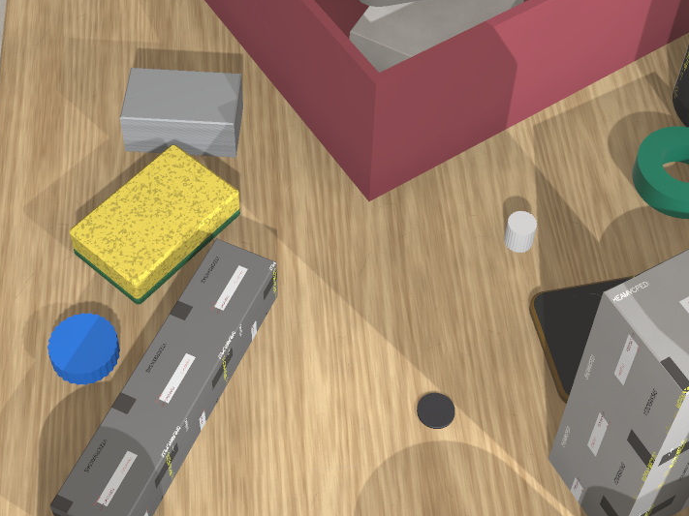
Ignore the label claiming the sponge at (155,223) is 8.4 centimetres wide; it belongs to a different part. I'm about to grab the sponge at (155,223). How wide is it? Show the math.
Depth: about 82.5 cm
Endpoints: (123, 185), (190, 259)
Apparent size = sqrt((190 - 123)^2 + (259 - 185)^2) = 100 px
Focal length: about 1290 px
Real size = depth * apparent size / focal length = 82.5 * 100 / 1290 = 6.4 cm
